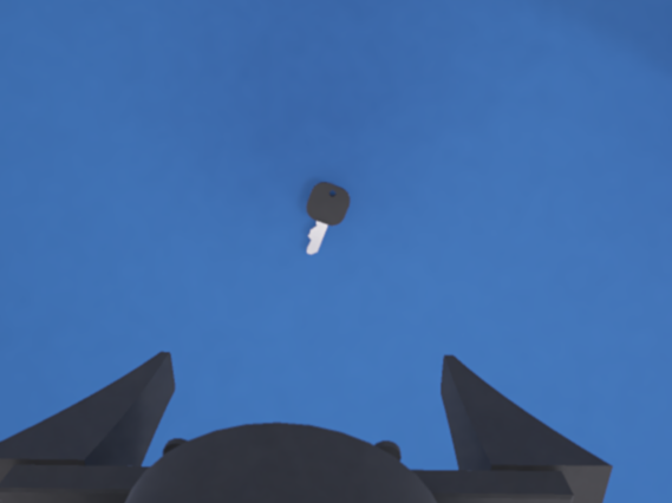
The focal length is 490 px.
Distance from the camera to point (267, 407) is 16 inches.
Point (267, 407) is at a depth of 16 inches.
